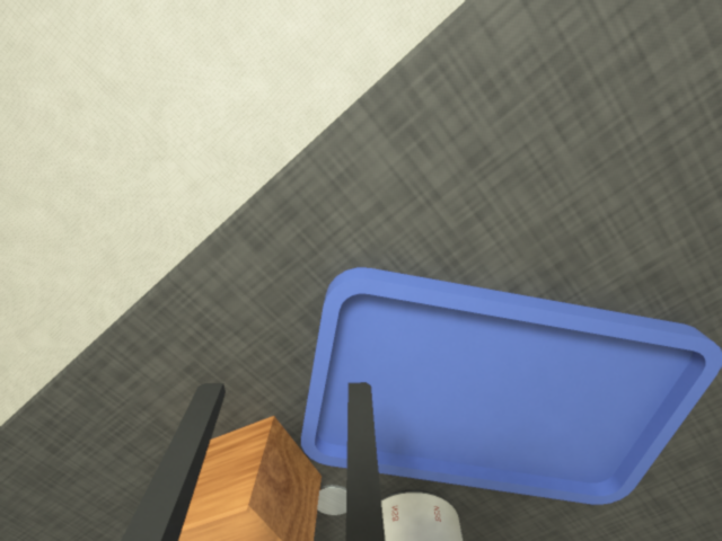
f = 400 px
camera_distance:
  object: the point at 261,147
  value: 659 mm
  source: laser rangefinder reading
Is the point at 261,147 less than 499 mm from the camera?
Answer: no
